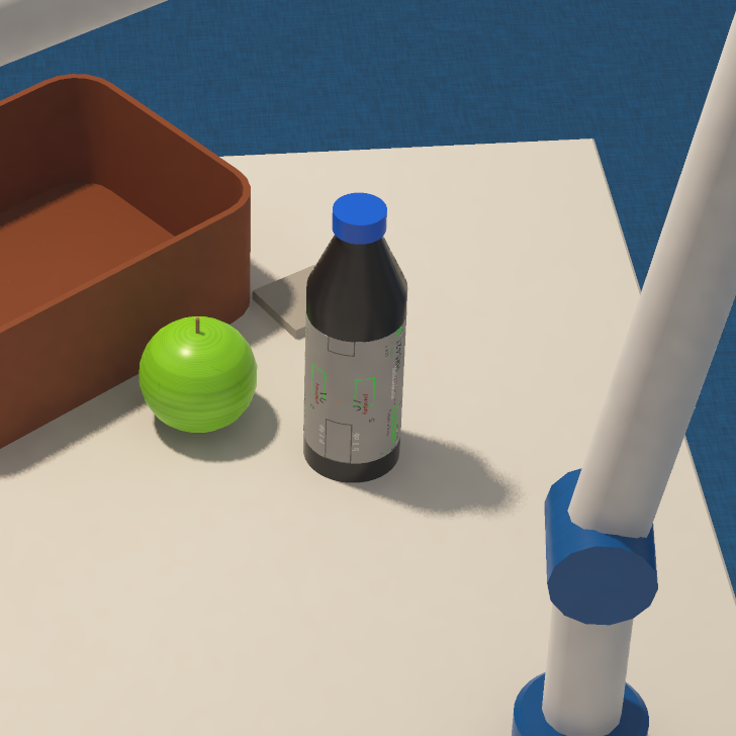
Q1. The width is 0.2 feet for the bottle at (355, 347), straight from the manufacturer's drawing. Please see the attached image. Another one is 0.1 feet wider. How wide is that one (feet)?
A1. 0.3 feet

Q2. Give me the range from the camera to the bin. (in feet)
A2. 6.6 feet

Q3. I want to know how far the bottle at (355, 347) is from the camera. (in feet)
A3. 5.8 feet

